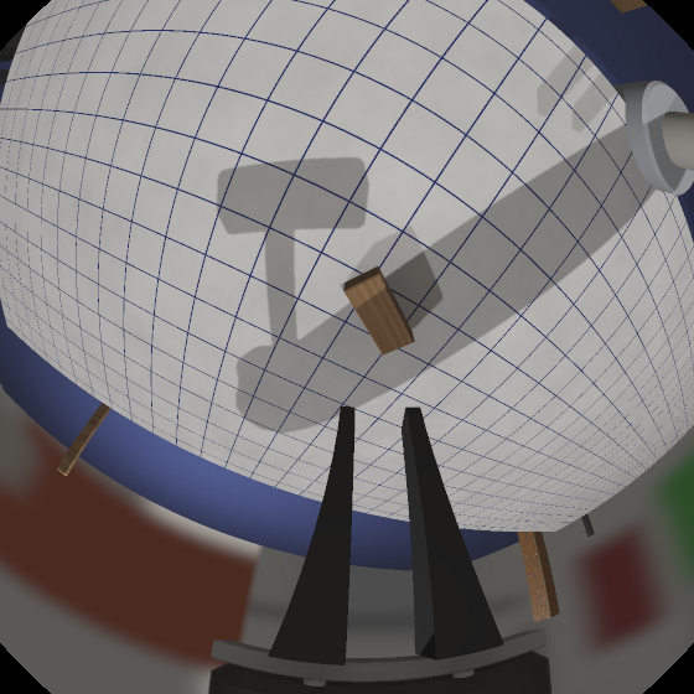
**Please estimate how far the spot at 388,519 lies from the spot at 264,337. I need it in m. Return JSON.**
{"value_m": 2.827}

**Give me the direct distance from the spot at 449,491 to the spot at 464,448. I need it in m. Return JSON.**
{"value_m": 0.102}

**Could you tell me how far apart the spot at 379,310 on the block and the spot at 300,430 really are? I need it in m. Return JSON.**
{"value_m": 0.15}

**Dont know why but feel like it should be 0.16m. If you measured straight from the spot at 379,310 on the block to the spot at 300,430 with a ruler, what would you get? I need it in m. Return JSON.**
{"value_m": 0.15}

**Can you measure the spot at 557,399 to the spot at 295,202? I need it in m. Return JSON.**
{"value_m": 0.279}

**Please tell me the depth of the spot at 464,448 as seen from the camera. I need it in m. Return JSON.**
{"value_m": 0.262}

